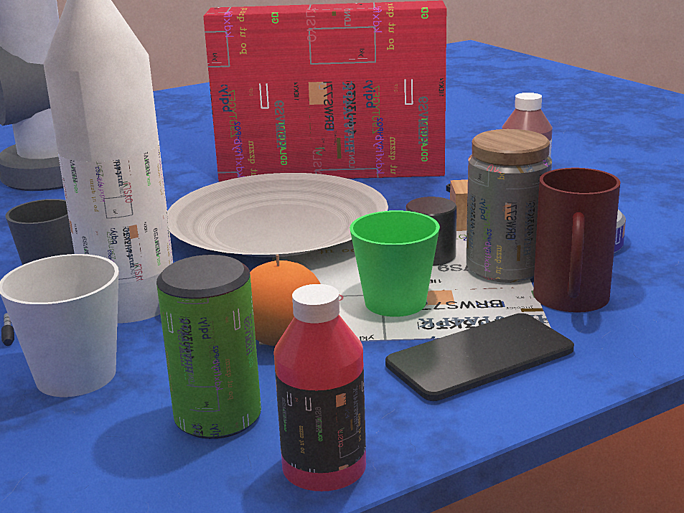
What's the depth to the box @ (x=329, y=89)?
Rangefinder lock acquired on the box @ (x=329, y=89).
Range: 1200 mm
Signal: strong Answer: 1200 mm.
